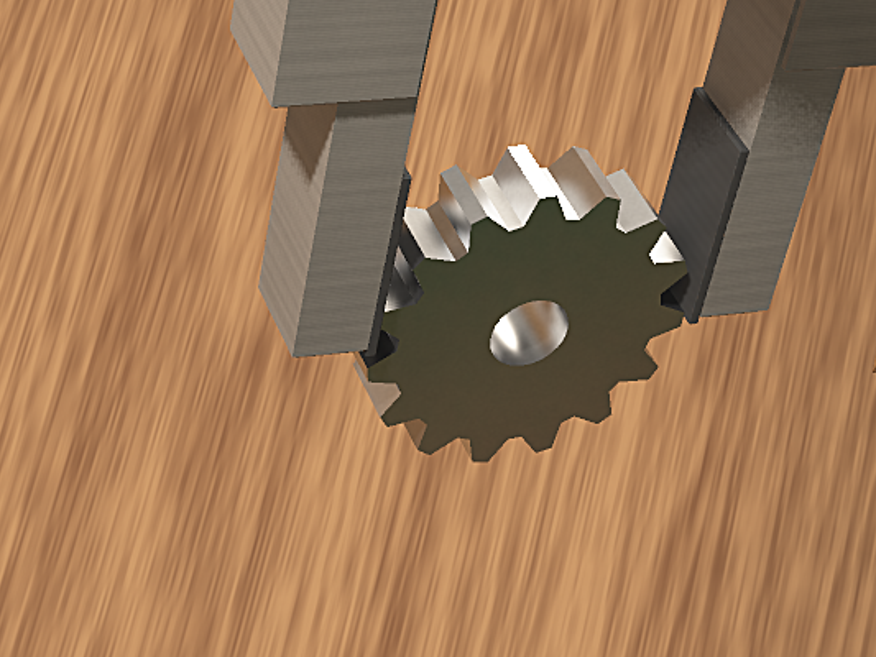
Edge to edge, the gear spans 5.5 centimeters.
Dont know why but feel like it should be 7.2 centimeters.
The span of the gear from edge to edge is 5.5 centimeters.
